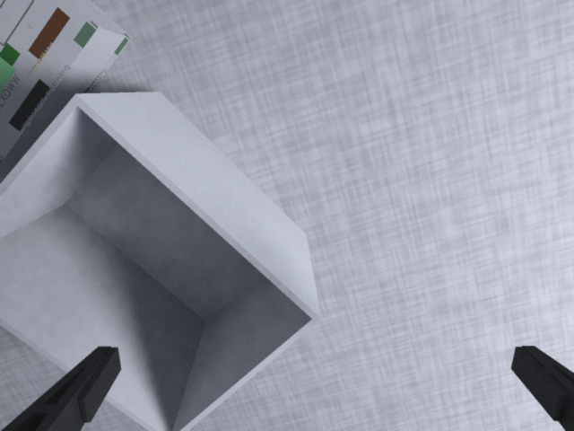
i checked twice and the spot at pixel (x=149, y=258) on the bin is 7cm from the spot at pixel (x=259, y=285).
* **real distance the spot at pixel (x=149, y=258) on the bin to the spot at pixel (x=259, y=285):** 7cm
